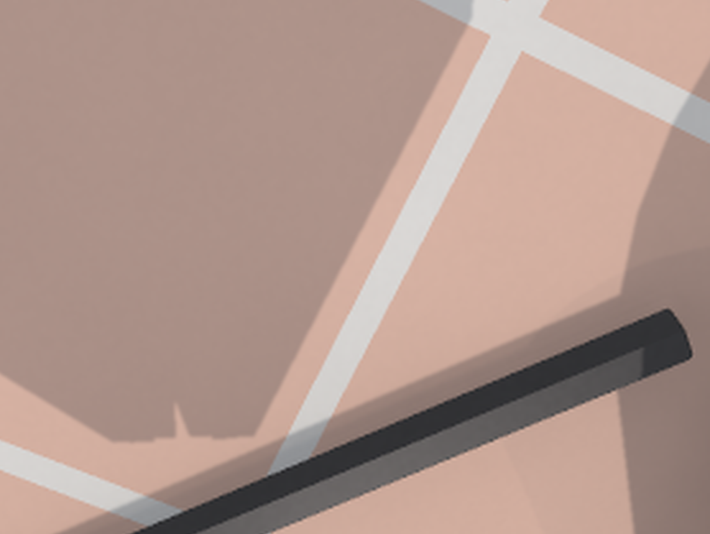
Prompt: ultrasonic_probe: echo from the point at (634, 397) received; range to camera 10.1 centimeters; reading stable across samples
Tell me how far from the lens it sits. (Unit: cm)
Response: The depth is 10.1 centimeters.

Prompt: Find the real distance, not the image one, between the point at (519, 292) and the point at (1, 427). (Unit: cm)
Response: It comes to 4.8 centimeters.

